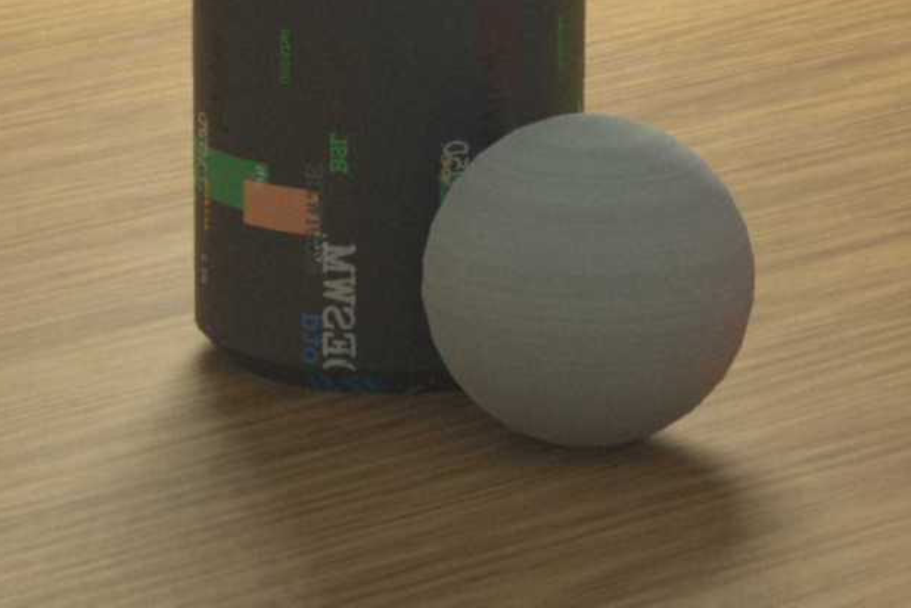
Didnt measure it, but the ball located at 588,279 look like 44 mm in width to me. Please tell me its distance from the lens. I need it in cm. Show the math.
Physical span ≈ 5.6 cm
Endpoints: (423, 280), (754, 280)
Span in pixels = 754 − 423 = 331 px
Focal length ≈ 5140 px
Distance from the camera = focal length × physical span / span in pixels = 5140 × 5.6 / 331 = 87.0 cm
